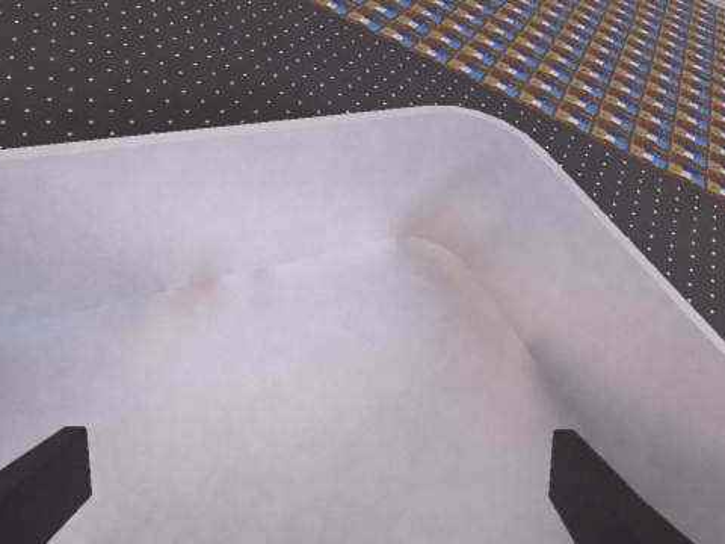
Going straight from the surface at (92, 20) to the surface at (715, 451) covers 13.6 in.
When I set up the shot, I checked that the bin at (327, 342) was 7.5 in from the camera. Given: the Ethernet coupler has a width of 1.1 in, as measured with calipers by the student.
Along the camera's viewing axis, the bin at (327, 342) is 7.5 in out.
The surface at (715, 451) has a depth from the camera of 5.7 in.
